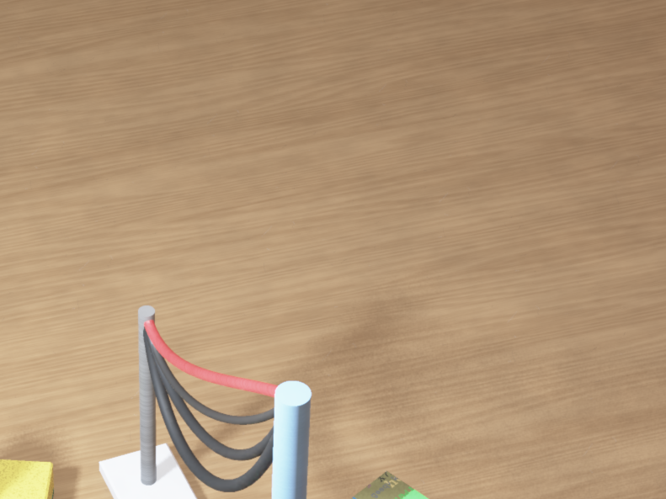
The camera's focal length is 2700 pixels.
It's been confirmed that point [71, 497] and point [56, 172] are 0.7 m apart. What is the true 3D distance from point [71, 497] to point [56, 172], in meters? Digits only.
0.7
